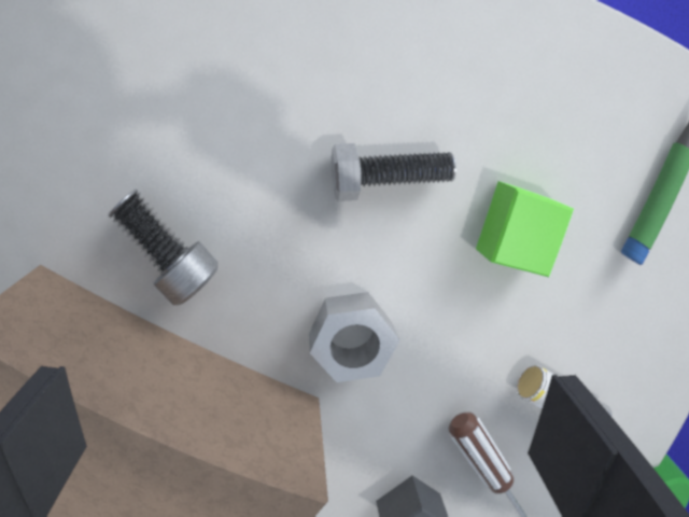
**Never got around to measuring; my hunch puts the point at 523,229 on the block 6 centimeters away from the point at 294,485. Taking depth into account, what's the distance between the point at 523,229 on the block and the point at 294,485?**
13 centimeters.

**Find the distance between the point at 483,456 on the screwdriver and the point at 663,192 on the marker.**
16 centimeters.

